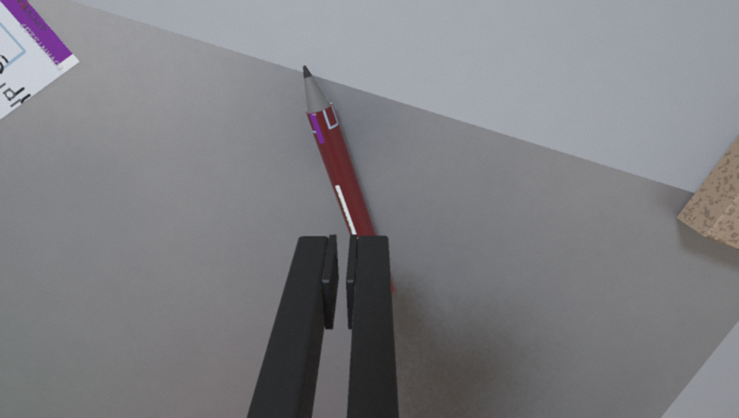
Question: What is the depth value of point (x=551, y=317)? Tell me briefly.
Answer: I'd estimate 24.7 cm.

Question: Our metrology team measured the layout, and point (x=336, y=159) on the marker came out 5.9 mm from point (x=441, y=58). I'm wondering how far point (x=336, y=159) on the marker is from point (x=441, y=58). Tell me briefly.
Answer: It looks closer to 5.9 cm, so I'd double-check that 5.9 mm.

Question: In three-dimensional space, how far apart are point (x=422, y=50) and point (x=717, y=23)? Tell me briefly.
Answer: Around 12.1 cm, point to point.

